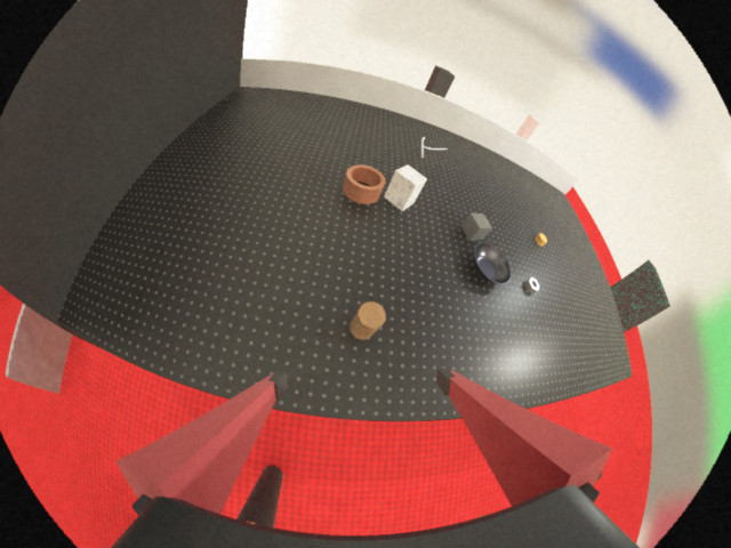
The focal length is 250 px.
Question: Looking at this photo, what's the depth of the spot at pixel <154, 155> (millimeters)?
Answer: 496 millimeters

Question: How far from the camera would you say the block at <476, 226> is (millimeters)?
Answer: 593 millimeters

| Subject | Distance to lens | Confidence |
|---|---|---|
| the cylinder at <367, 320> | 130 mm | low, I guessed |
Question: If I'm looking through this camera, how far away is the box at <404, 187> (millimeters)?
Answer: 560 millimeters

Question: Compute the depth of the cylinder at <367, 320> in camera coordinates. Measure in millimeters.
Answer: 368 millimeters

